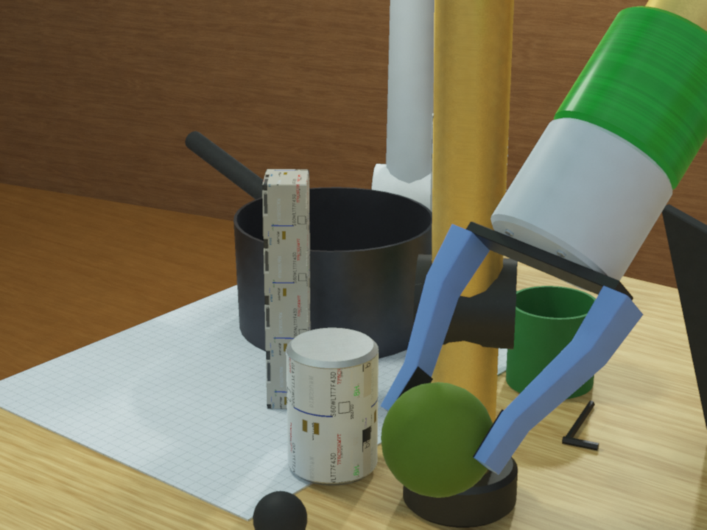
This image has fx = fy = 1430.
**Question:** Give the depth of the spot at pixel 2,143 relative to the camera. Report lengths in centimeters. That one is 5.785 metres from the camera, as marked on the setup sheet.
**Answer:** The depth is 578.5 centimetres.

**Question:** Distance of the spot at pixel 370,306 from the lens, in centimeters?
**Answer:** 178.3 centimetres from the camera.

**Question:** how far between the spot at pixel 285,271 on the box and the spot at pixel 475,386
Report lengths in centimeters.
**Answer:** 31 centimetres

